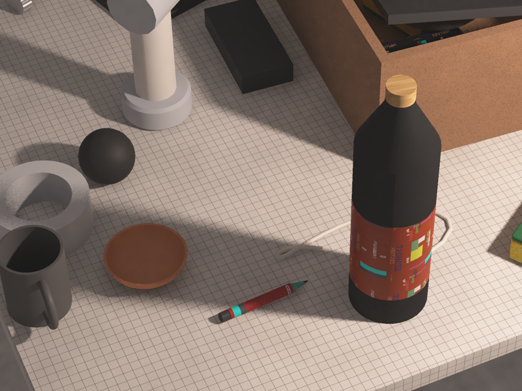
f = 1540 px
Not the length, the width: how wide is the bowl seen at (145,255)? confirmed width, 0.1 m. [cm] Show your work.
True span ≈ 10.0 cm, as given
No estimate is needed, so the answer is 10.0 cm.
